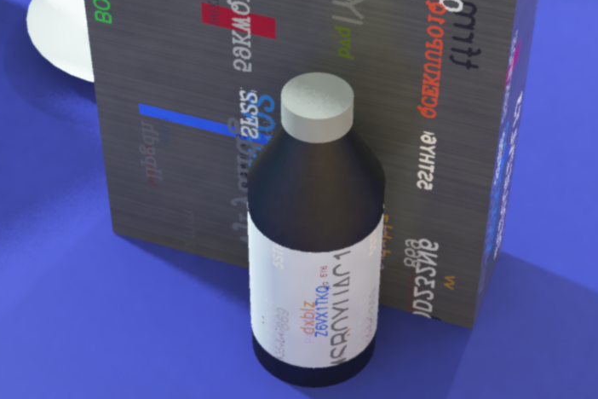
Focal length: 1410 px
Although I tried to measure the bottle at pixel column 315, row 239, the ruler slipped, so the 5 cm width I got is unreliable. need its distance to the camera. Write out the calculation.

Real span ≈ 5.8 cm
Edge pixels: (249, 230), (382, 230)
Span in the image = 382 − 249 = 133 px
Distance = focal length × real span / span in the image = 1410 × 5.8 / 133 = 61.5 cm
